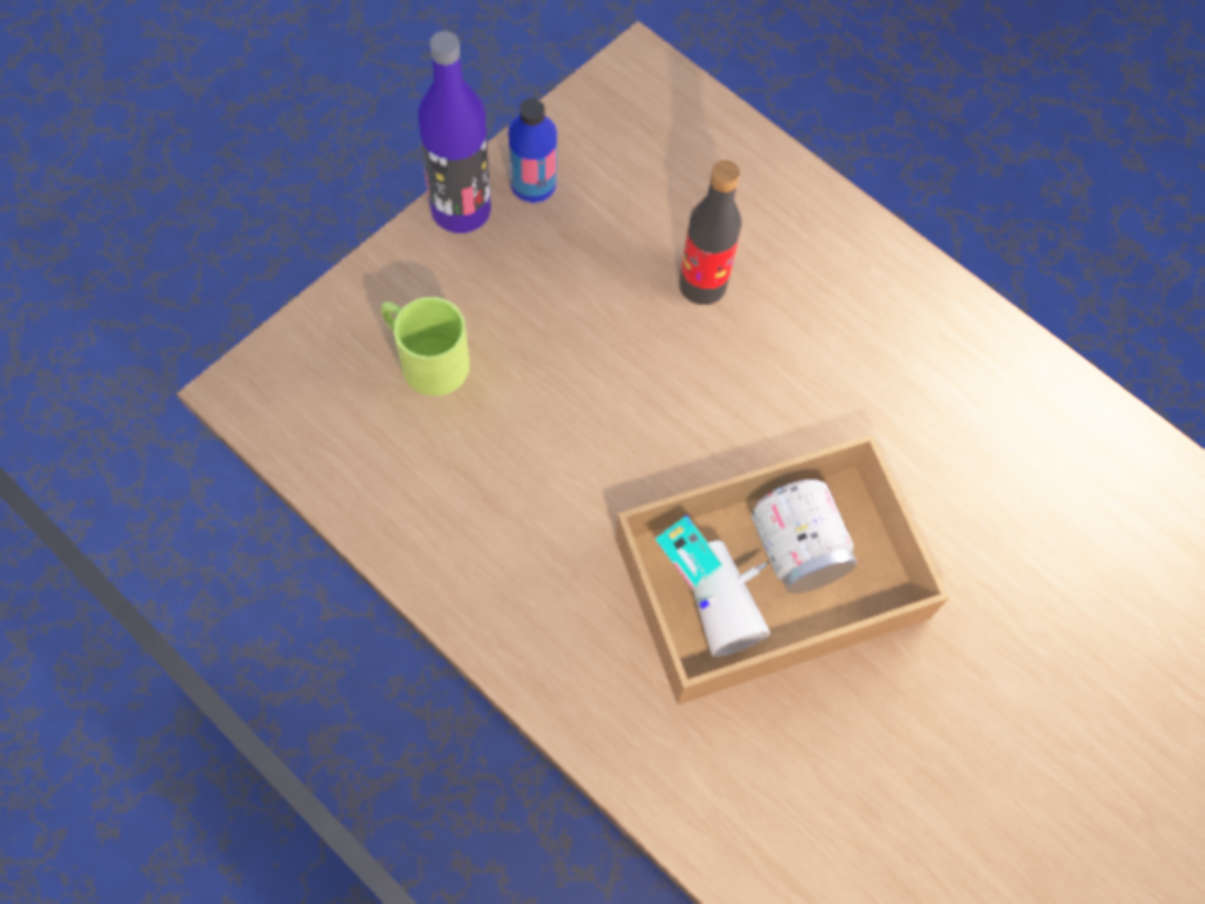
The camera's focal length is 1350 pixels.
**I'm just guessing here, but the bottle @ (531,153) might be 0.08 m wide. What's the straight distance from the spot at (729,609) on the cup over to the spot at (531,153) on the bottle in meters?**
0.59 m

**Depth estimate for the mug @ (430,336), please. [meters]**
1.6 m

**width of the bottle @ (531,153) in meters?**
0.06 m

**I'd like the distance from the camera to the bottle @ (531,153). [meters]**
1.6 m

